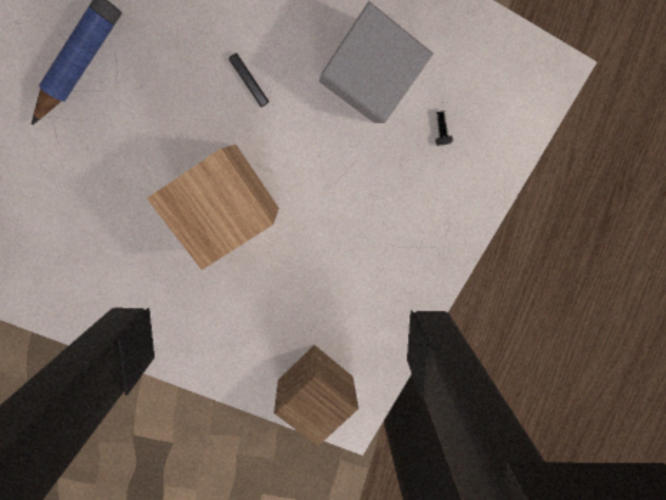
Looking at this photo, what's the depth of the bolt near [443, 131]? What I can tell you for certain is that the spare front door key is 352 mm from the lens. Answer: 340 mm
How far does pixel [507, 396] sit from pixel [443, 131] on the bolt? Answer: 1467 mm
